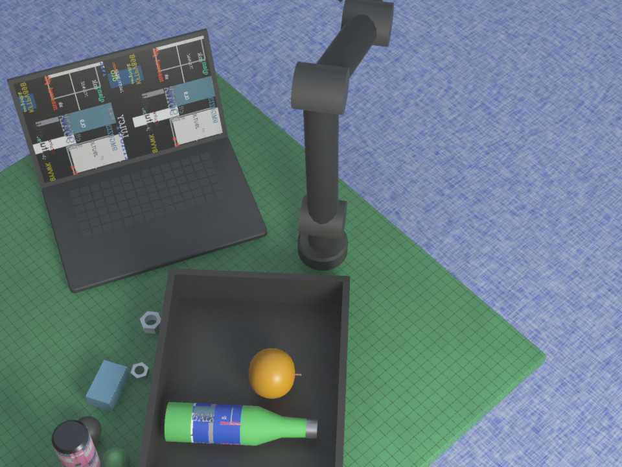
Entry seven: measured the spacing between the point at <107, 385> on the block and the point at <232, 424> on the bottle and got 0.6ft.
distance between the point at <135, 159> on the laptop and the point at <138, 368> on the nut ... 1.2ft
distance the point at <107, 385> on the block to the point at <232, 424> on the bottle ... 0.6ft
